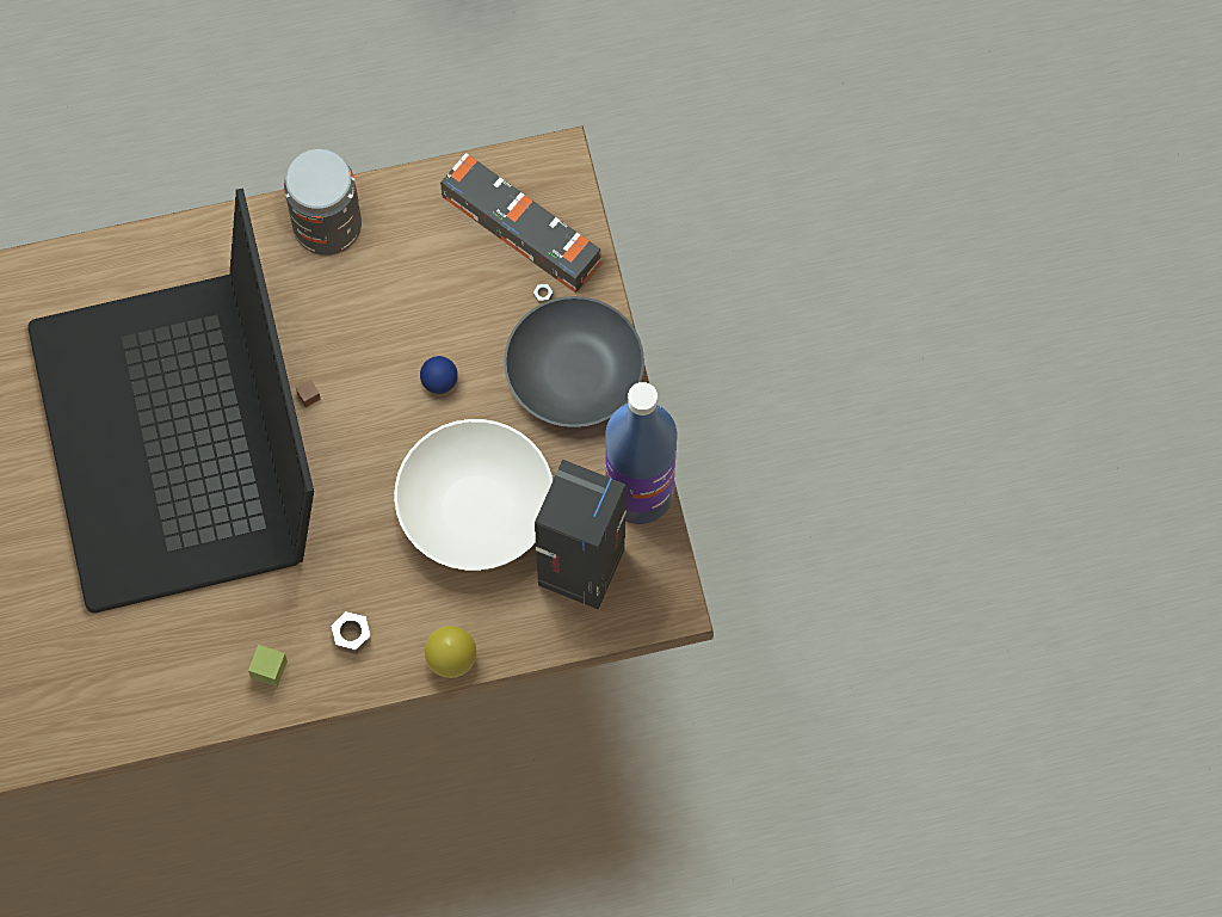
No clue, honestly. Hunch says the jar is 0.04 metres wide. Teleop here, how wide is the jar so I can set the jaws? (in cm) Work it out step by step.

Distance: about 360.4 cm
Endpoints: (288, 207), (357, 195)
Apparent size = sqrt((357 - 288)^2 + (207 - 195)^2) = 70 px
Focal length: about 3240 px
Actual size = distance * apparent size / focal length = 360.4 * 70 / 3240 = 7.8 cm
